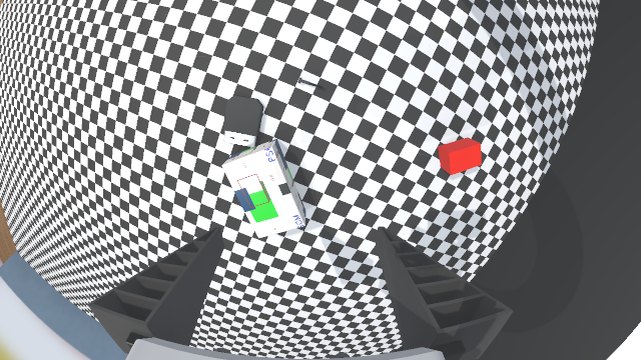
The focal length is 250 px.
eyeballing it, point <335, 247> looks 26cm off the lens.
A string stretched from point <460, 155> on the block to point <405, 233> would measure 11.7cm.
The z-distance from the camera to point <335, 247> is 28.9cm.
